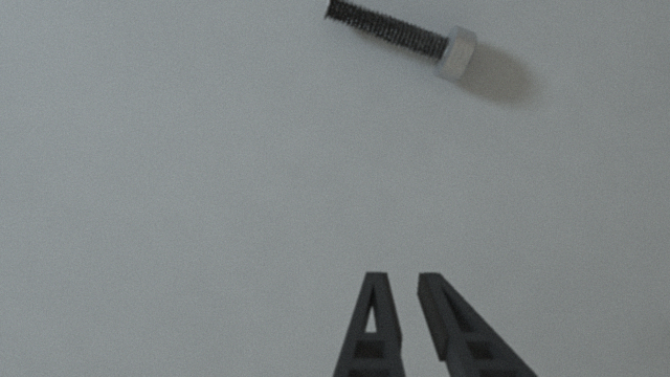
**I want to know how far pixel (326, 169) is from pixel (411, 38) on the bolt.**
Around 7.4 cm, point to point.

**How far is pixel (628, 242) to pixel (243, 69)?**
I'd say 21.6 cm.

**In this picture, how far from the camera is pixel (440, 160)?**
Around 22.4 cm.

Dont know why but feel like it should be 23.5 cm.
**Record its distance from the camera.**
It's roughly 22.4 cm from the lens.

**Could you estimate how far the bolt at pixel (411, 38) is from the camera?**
Somewhere near 19.2 cm.

